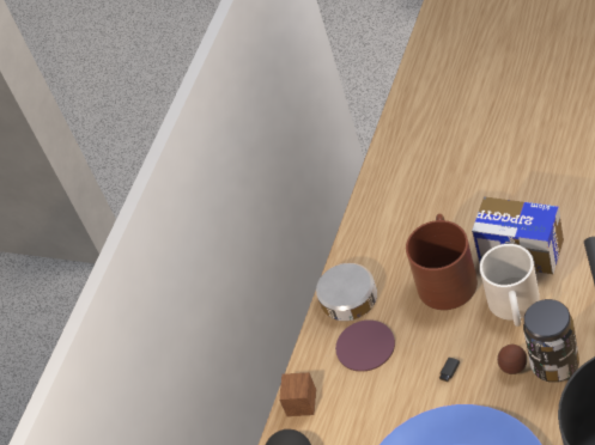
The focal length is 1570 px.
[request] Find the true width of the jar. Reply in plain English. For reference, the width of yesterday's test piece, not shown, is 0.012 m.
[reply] In reality, the jar is 0.07 m wide.
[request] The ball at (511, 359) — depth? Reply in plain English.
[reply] Measured from the camera, the ball at (511, 359) is 2.14 m away.
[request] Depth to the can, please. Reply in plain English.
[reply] The distance between the lens and the can is 2.26 m.
